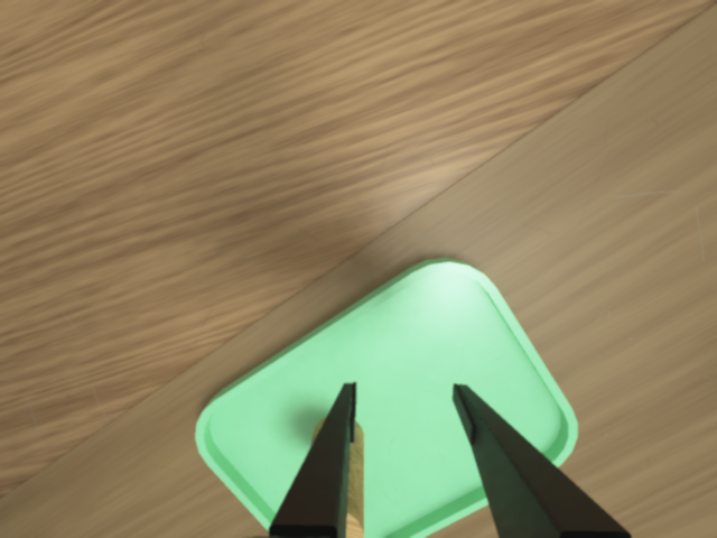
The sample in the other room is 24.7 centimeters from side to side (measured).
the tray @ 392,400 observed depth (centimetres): 22.7
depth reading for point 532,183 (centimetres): 19.7
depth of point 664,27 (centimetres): 18.1
